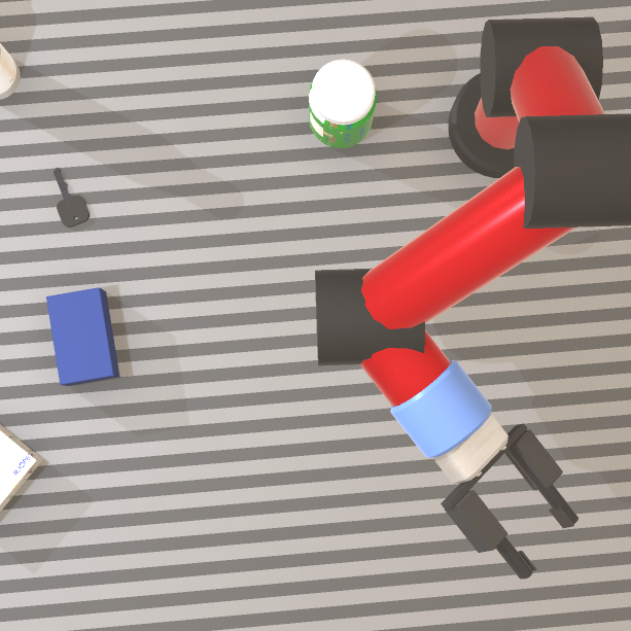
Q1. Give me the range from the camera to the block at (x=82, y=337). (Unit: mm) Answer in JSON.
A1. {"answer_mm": 1049}

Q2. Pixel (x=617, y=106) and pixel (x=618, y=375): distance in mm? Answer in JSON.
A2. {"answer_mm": 262}

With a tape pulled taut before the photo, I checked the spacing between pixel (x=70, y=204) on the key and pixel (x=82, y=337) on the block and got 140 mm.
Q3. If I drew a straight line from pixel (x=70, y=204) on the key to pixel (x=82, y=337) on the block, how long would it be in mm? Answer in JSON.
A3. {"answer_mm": 140}

